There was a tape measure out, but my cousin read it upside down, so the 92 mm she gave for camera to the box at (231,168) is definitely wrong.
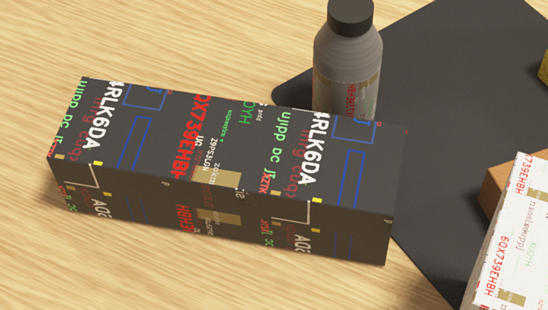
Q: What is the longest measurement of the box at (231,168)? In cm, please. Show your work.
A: Distance from the camera ~ 52.3 cm
Edges: (54, 139), (396, 195)
Apparent span = sqrt((396 - 54)**2 + (195 - 139)**2) = 347 px
Focal length ~ 830 px
True span = distance from the camera * apparent span / focal length = 52.3 * 347 / 830 = 21.9 cm
